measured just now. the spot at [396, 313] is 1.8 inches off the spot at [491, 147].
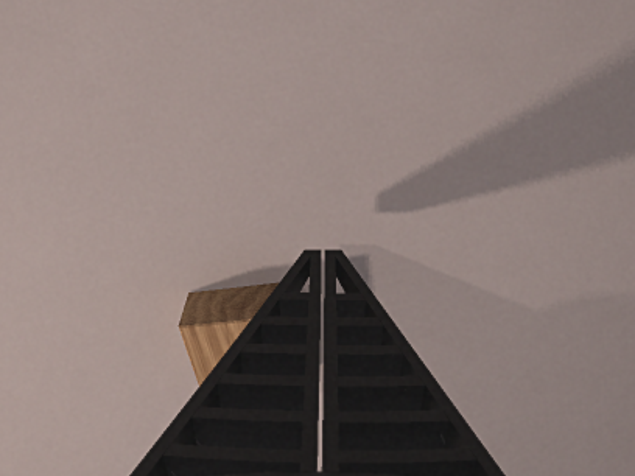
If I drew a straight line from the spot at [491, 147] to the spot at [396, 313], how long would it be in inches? 1.8 inches
